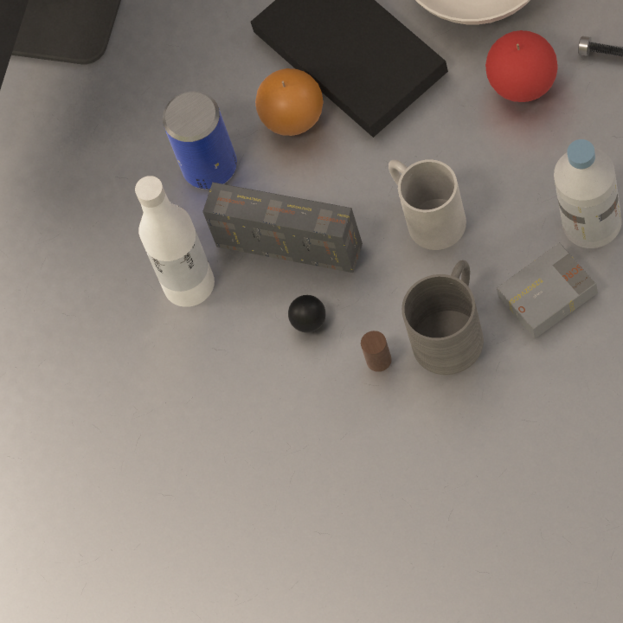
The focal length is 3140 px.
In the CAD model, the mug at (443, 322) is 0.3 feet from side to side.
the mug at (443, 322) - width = 0.3 feet
